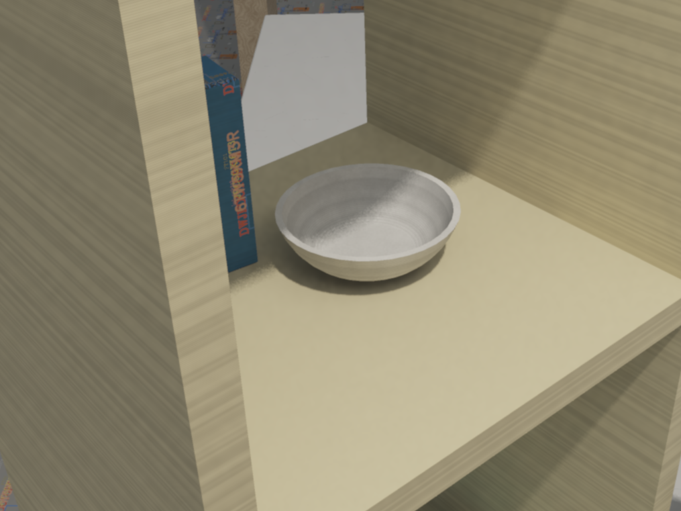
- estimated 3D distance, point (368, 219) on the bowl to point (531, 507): 0.22 m
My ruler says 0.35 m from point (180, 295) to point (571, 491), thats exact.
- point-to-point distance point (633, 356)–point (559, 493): 0.16 m
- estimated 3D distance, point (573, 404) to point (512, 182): 0.11 m
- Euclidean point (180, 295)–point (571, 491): 0.35 m
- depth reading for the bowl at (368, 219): 0.44 m
